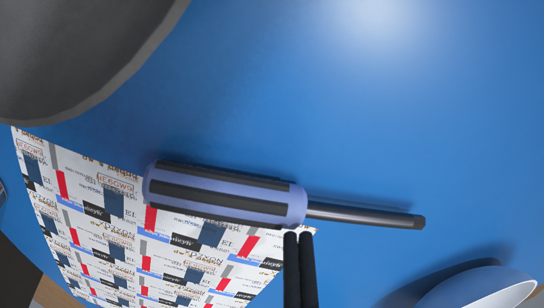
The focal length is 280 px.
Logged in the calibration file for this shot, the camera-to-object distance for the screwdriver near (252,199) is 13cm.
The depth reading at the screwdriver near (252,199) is 13cm.
